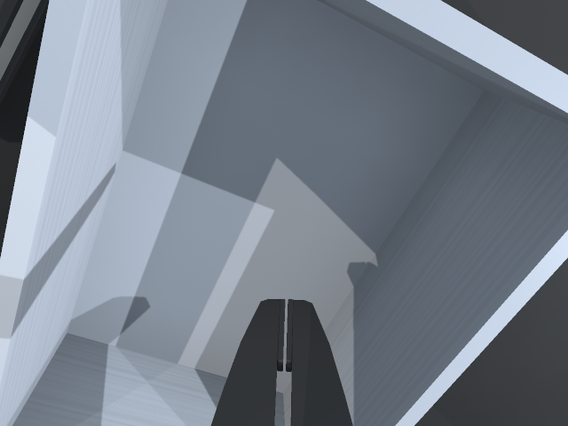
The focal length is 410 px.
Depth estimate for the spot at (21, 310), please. It's roughly 116 millimetres from the lens.
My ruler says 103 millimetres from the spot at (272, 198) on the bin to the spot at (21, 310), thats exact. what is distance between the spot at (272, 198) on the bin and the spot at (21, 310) 103 millimetres
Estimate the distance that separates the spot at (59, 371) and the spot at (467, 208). Straight line: 197 millimetres.
